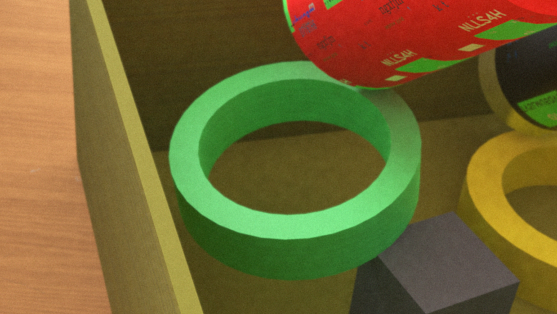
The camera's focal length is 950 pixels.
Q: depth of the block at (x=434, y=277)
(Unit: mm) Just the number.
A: 354
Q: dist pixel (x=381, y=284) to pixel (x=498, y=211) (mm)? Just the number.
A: 84
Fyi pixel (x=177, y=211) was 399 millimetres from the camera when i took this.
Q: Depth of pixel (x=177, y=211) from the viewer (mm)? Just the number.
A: 399
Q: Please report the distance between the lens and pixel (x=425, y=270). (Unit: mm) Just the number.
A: 326
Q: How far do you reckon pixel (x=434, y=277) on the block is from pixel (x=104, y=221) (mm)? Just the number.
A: 118
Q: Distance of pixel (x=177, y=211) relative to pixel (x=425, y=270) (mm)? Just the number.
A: 119
